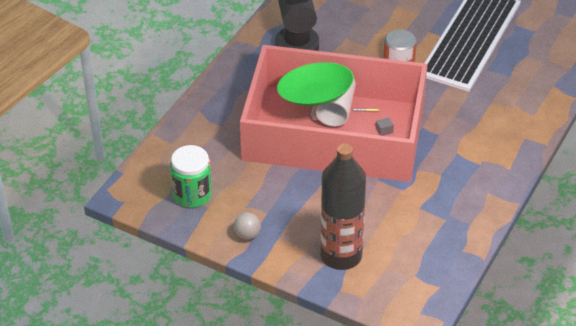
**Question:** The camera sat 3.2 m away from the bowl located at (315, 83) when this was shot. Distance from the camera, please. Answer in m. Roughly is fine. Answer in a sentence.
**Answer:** The distance between the lens and the bowl located at (315, 83) is 3.2 m.

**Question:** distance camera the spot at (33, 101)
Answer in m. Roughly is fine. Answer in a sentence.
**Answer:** The spot at (33, 101) is at a depth of 4.3 m.

